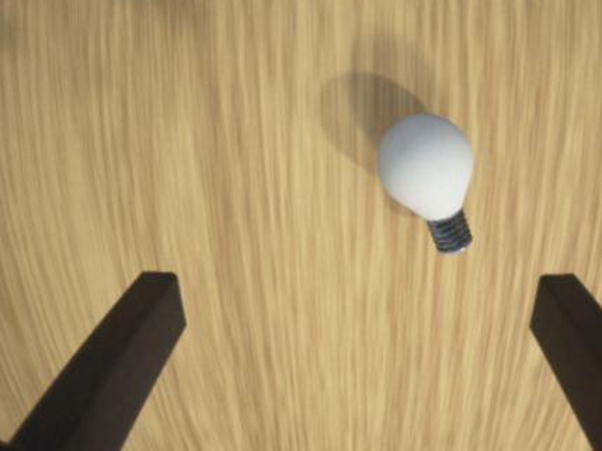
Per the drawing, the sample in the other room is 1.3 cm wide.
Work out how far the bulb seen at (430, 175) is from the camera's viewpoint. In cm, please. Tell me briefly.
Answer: 16.3 cm or so.
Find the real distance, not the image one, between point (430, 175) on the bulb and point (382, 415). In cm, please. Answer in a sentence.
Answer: They're about 15.8 cm apart.
